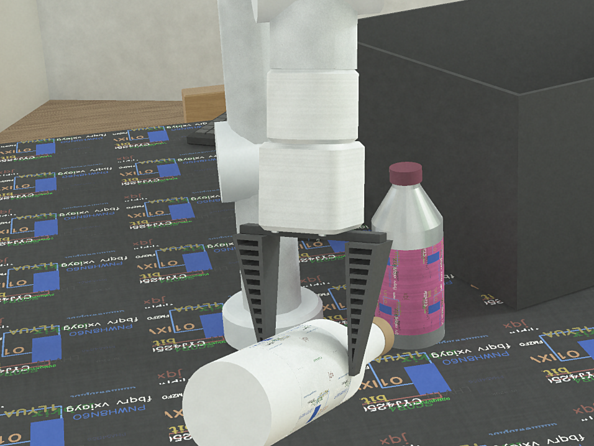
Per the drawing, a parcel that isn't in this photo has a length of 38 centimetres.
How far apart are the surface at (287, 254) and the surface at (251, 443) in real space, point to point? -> 44.4 centimetres.
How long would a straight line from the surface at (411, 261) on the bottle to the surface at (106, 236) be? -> 48.8 centimetres.
